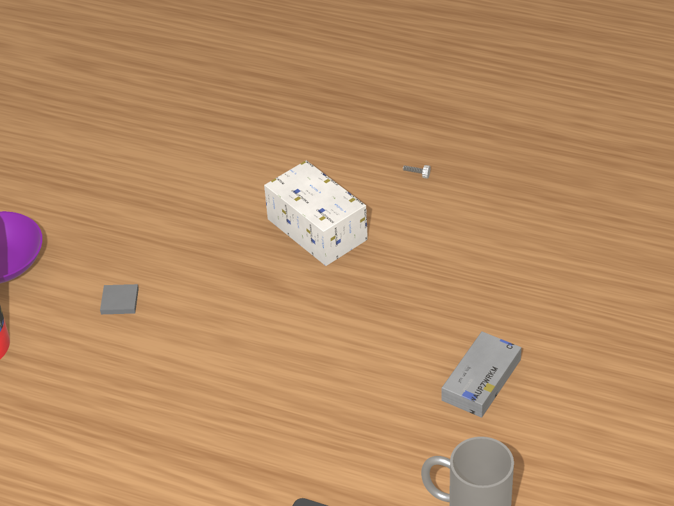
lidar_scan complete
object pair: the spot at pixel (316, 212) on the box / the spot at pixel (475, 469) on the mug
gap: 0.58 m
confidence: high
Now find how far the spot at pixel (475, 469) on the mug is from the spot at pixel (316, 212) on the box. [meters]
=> 0.58
